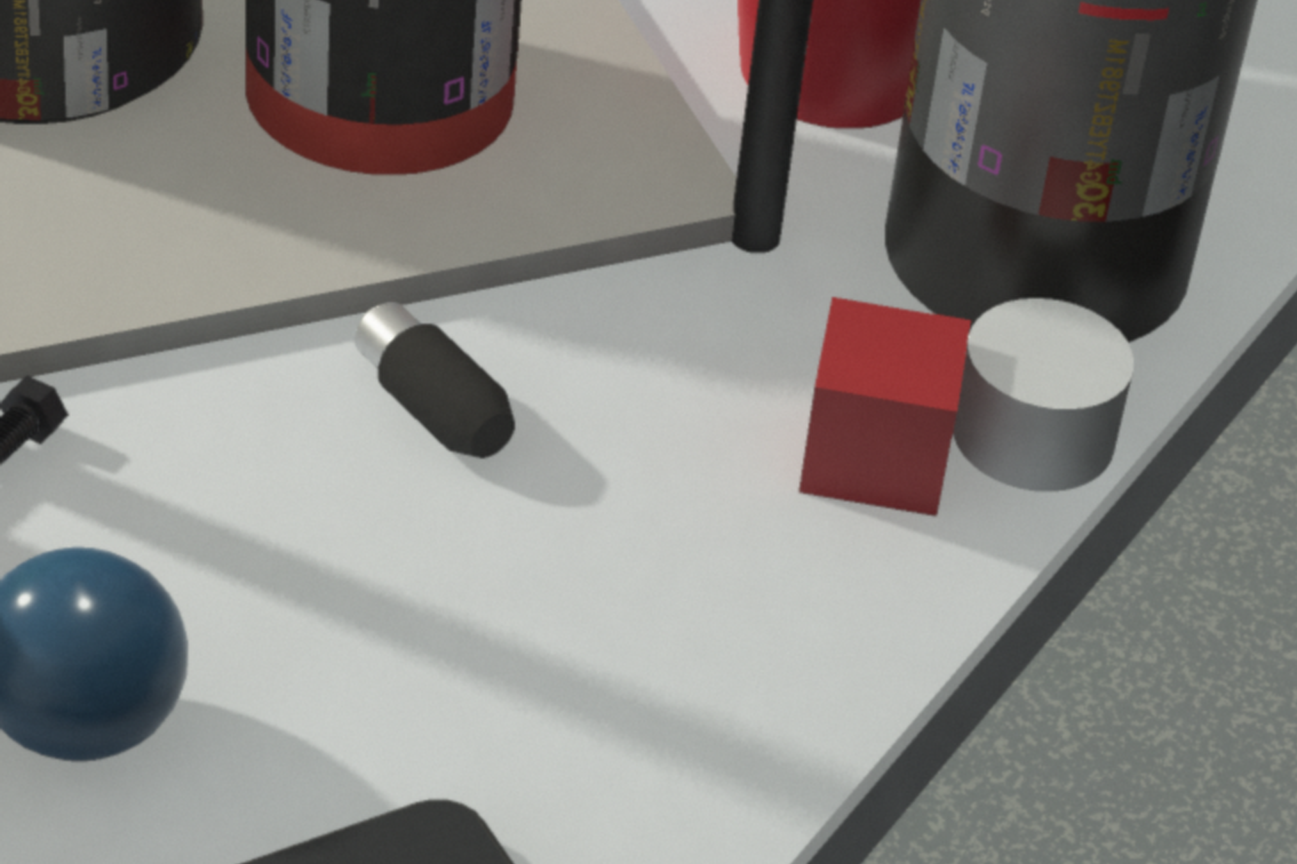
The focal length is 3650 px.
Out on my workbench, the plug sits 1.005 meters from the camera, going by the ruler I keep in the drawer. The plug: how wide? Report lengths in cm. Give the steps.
Distance ≈ 100.5 cm (given)
Endpoints: (407, 409), (462, 351)
Size in pixels = sqrt((462 - 407)^2 + (409 - 351)^2) = 80 px
True size = distance * size in pixels / focal length = 100.5 * 80 / 3650 = 2.2 cm
